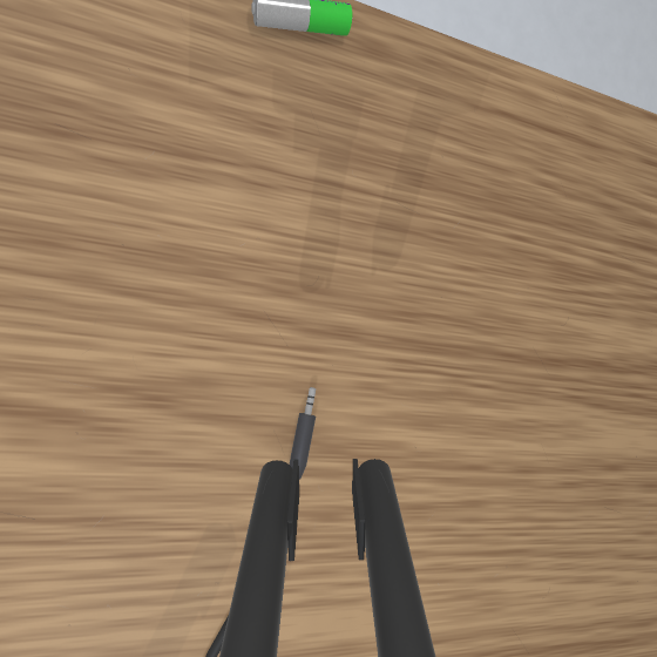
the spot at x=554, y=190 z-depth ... 0.273 metres
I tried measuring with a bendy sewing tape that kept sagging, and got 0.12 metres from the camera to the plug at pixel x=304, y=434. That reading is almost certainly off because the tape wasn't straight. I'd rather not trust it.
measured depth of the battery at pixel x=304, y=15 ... 0.212 metres
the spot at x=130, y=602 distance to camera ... 0.192 metres
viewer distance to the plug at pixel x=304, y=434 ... 0.209 metres
